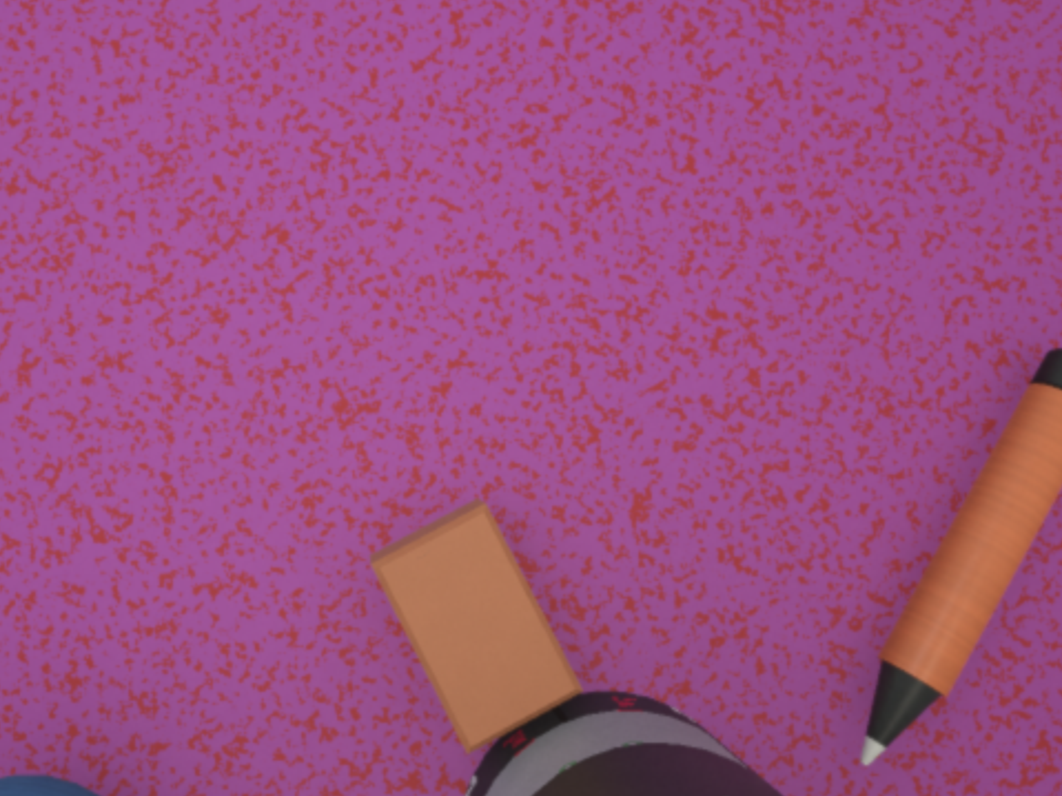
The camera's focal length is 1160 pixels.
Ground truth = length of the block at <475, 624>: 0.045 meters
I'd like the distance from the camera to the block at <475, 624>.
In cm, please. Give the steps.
Real size ≈ 4.5 cm (from the question)
Opposite edges: (423, 526), (524, 721)
Size in the image = √((524 - 423)² + (721 - 526)²) = 220 px
Depth = focal length · real size / size in the image = 1160 · 4.5 / 220 = 23.7 cm
